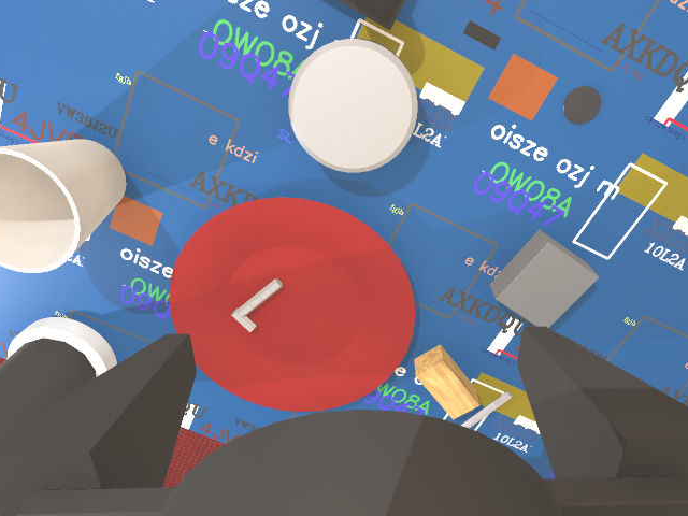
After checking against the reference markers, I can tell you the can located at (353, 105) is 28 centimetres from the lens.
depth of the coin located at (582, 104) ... 29.7 centimetres
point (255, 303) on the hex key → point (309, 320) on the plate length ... 4.1 centimetres
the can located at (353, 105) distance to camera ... 28 centimetres
